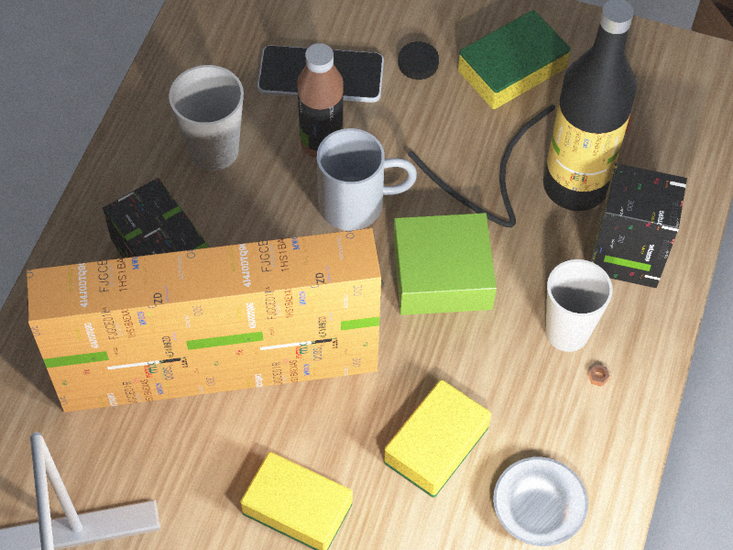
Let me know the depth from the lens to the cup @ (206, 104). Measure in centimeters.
167
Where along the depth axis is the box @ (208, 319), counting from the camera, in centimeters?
140
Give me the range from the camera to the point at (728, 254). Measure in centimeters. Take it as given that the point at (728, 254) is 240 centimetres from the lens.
240
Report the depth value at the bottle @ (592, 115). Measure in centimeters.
152
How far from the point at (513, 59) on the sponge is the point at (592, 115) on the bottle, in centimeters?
24
